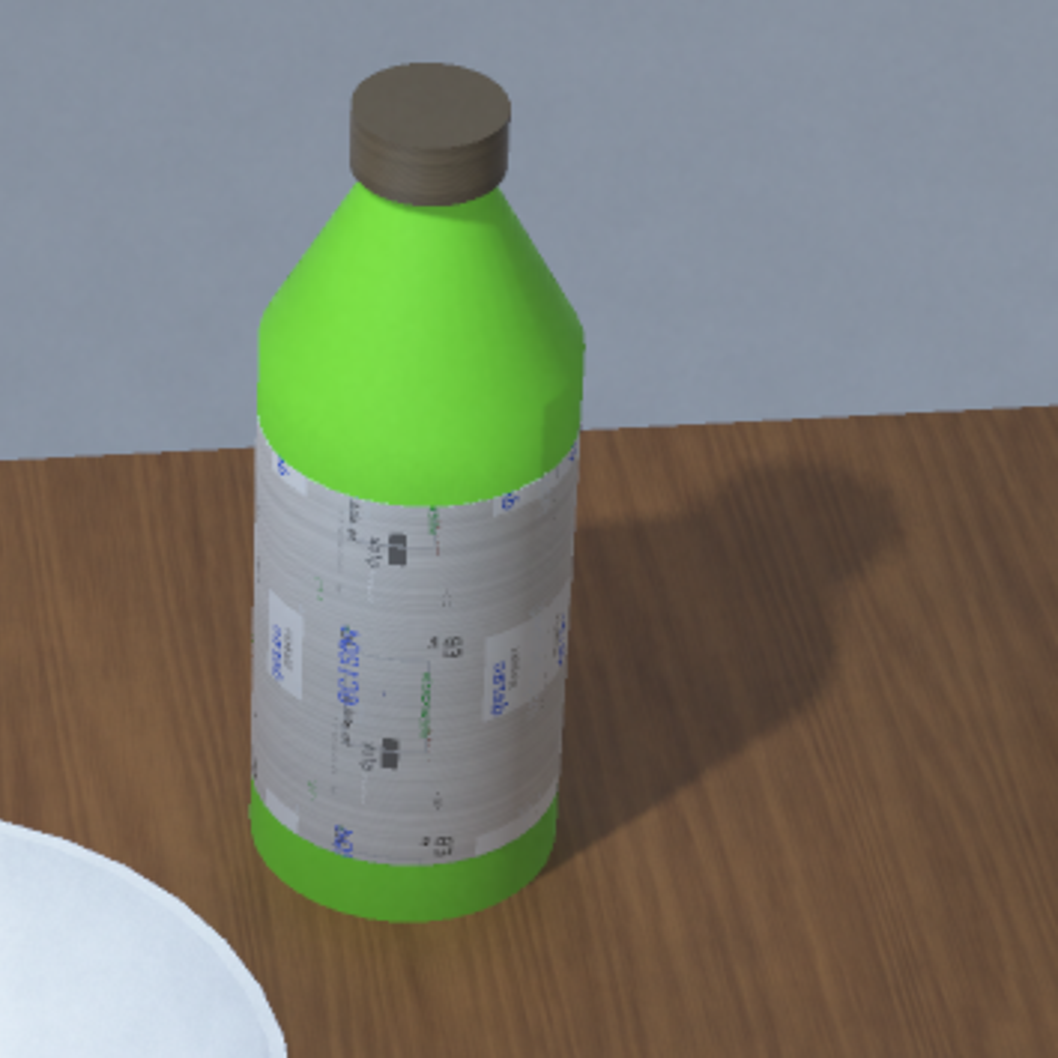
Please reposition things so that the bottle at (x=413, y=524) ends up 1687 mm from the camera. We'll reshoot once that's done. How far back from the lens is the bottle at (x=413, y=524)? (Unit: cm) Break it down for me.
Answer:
Physical size ≈ 6.2 cm
Opposite edges: (255, 489), (575, 496)
Apparent size = √((575 - 255)² + (496 - 489)²) = 320 px
Focal length ≈ 5290 px
Depth = focal length · physical size / apparent size = 5290 · 6.2 / 320 = 102.5 cm
